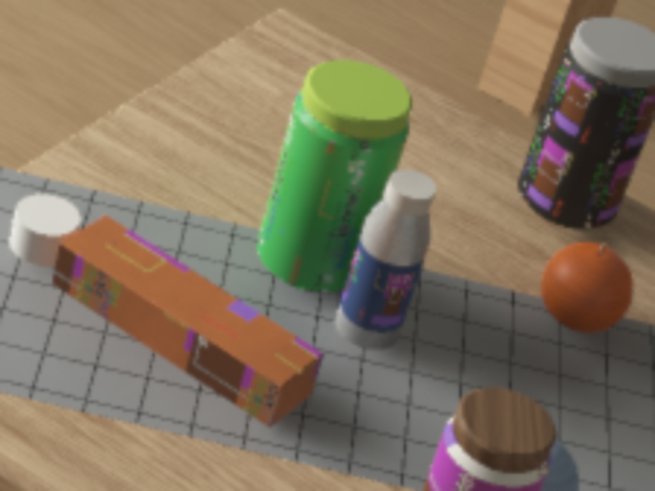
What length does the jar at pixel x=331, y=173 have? Roughly 0.15 m.
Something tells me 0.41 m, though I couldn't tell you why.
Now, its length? It measures roughly 0.15 m.
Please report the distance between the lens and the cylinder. The cylinder sits about 1.35 m away.
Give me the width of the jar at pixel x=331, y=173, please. Somewhere near 0.07 m.
